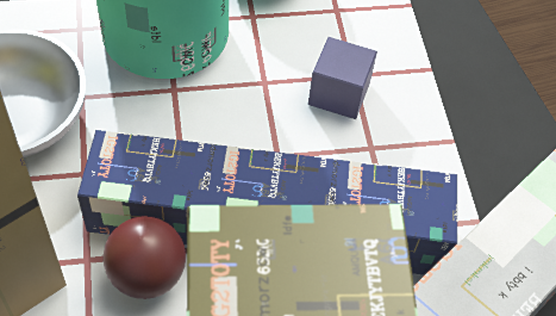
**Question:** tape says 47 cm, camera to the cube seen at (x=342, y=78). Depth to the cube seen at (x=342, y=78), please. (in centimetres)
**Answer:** 47

